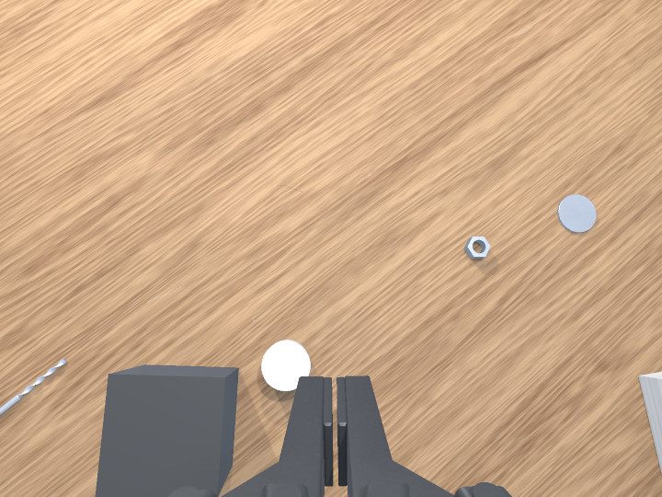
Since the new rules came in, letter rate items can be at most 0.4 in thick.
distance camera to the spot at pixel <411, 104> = 12.6 in
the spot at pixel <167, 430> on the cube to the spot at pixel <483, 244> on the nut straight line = 8.2 in
